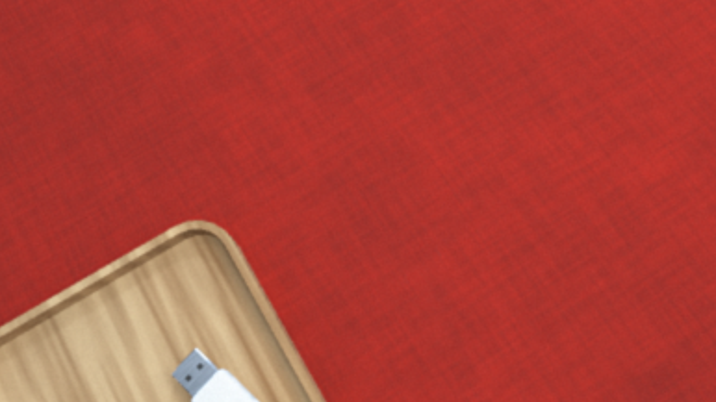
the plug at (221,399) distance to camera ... 23.4 cm.
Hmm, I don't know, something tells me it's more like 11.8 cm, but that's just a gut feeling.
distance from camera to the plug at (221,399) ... 23.4 cm.
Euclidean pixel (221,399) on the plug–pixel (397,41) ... 14.8 cm.
